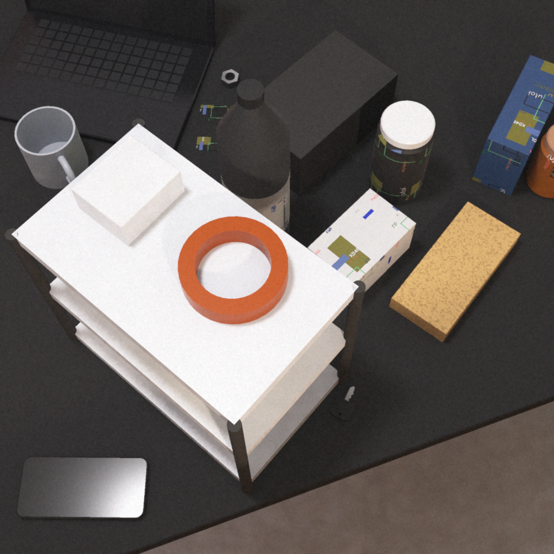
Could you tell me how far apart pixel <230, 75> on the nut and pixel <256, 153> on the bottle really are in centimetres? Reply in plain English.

Pixel <230, 75> on the nut and pixel <256, 153> on the bottle are 40 cm apart.

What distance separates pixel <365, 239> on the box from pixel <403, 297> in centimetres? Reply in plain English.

From pixel <365, 239> on the box to pixel <403, 297> it is 9 cm.

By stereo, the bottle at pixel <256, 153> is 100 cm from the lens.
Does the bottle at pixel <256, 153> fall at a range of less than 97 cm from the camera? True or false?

false

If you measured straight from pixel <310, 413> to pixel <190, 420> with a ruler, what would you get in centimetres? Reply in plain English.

Going straight from pixel <310, 413> to pixel <190, 420> covers 17 cm.

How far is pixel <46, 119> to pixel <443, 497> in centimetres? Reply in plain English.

The straight-line distance between pixel <46, 119> and pixel <443, 497> is 128 cm.

